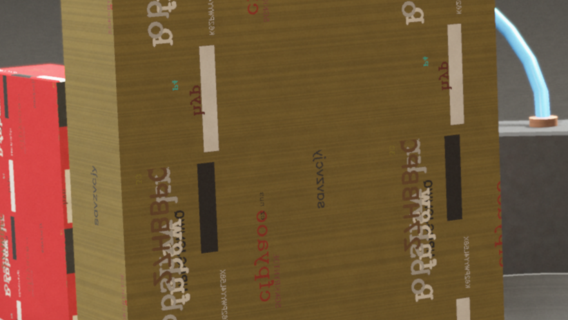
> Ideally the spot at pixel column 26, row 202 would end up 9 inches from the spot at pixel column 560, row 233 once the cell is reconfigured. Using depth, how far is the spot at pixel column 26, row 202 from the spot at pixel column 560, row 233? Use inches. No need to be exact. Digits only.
12
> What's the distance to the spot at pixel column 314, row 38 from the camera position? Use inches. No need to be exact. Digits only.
43
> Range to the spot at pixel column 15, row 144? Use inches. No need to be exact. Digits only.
54
